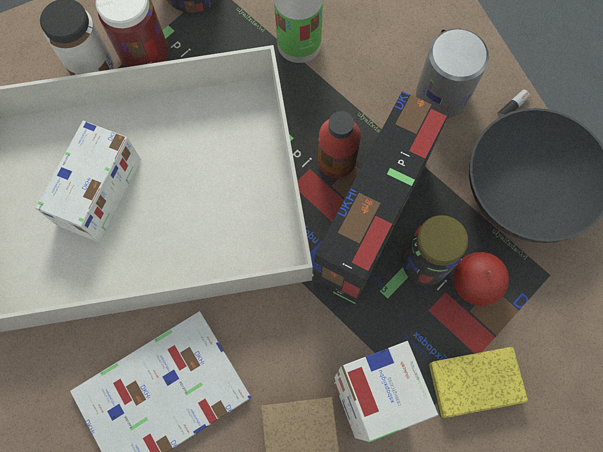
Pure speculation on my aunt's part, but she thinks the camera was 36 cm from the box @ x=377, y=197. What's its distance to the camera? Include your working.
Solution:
Physical span: about 25.4 cm
Endpoints: (328, 291), (424, 101)
Span in the image = sqrt((424 - 328)^2 + (291 - 101)^2) = 213 px
Focal length: about 660 px
Depth = focal length * physical span / span in the image = 660 * 25.4 / 213 = 78.7 cm
